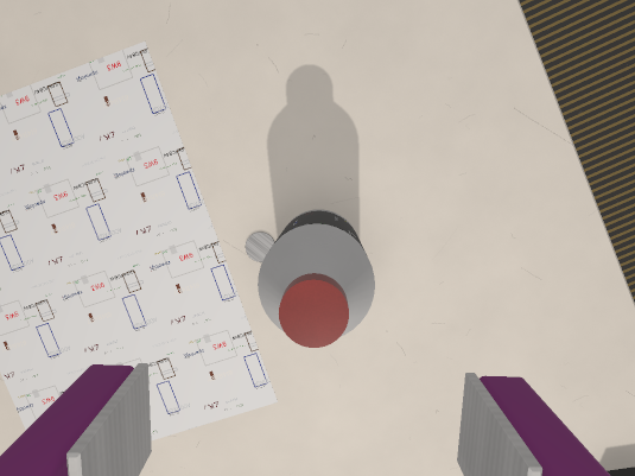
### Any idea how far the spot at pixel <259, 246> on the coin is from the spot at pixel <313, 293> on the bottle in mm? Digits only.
174

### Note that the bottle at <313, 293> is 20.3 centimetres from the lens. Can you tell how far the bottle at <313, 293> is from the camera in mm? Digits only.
203

